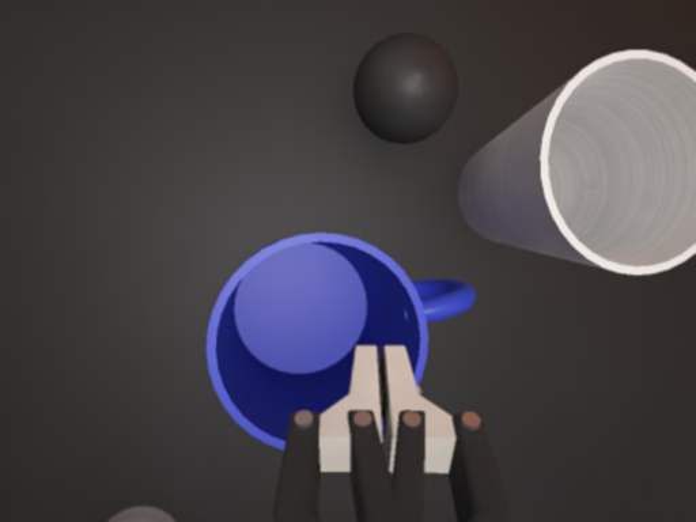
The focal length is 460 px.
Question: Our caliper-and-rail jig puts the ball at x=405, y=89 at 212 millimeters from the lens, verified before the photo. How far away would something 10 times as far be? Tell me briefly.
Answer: Going by the figure you gave, it's 2120 millimeters.

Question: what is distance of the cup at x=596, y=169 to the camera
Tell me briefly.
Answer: 244 millimeters from the camera.

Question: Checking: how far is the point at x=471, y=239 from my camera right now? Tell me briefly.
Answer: 276 millimeters.

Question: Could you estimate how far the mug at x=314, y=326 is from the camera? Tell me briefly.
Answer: 257 millimeters.

